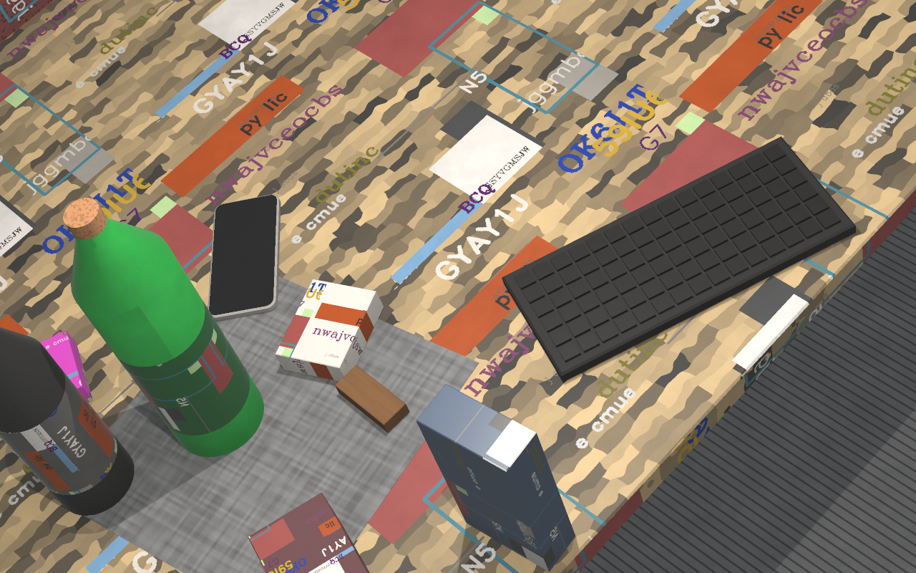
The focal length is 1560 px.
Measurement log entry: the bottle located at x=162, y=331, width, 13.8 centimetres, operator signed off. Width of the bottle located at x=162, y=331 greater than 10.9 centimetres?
Yes
